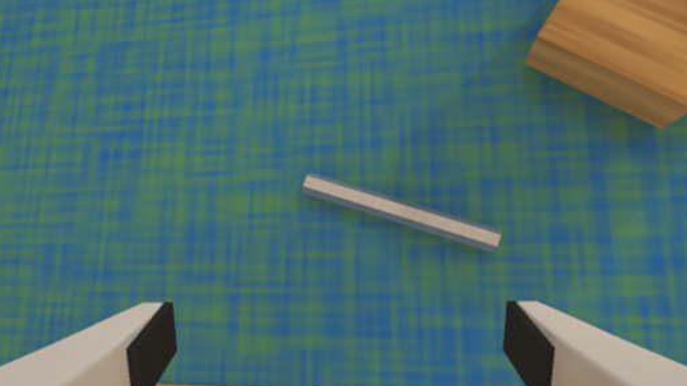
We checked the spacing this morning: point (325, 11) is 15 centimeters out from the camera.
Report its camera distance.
15 centimeters
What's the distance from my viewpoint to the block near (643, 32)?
~11.5 centimeters
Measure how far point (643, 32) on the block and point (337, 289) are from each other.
~10.2 centimeters
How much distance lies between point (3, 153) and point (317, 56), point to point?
~11.5 centimeters
